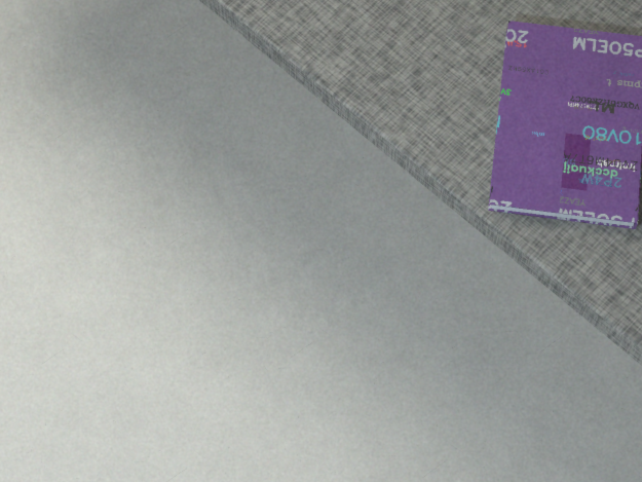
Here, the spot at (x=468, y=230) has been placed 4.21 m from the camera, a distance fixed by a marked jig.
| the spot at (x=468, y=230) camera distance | 4.21 m |
